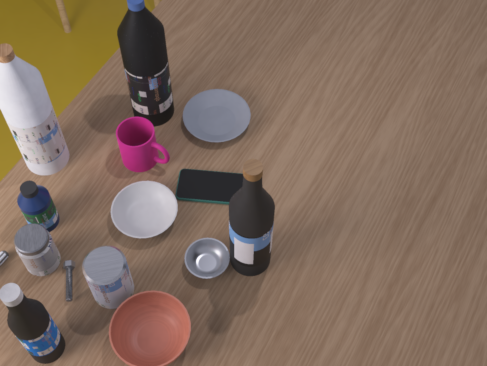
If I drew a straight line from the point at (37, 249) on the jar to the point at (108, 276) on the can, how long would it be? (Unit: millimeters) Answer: They're about 144 millimeters apart.
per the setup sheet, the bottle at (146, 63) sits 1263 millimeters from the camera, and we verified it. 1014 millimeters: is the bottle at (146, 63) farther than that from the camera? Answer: Yes.
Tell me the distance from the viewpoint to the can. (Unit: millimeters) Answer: 1114 millimeters.
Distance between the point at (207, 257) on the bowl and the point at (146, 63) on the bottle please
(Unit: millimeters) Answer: Straight line: 382 millimeters.
